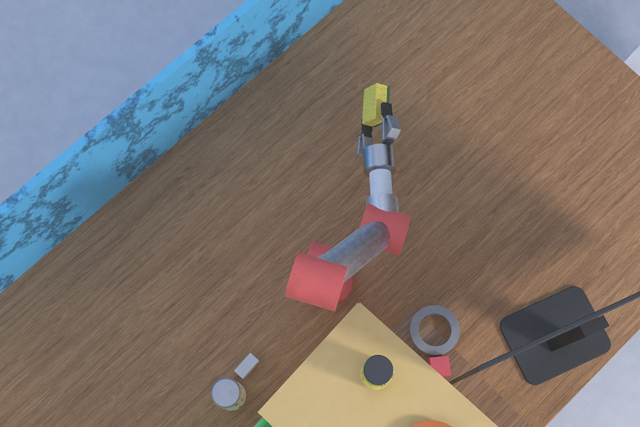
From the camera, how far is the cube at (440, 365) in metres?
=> 1.91 m
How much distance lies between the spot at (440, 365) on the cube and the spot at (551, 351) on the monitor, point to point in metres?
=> 0.26 m
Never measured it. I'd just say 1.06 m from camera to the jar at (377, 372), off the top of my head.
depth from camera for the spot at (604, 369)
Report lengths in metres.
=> 2.63 m
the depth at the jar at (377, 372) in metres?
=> 1.6 m
